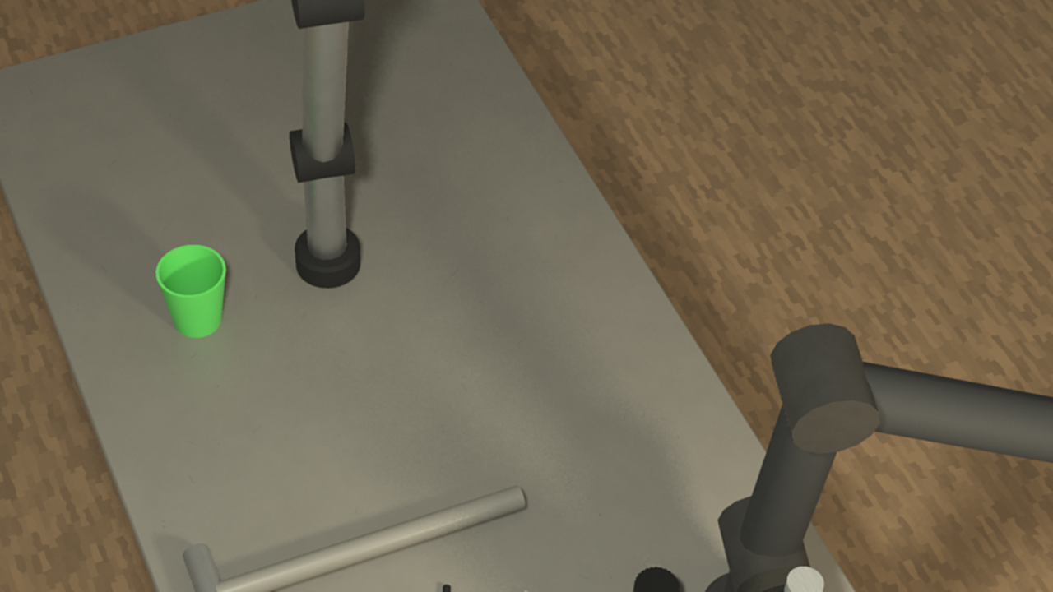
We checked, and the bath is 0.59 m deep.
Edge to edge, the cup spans 0.06 m.
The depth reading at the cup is 2.13 m.
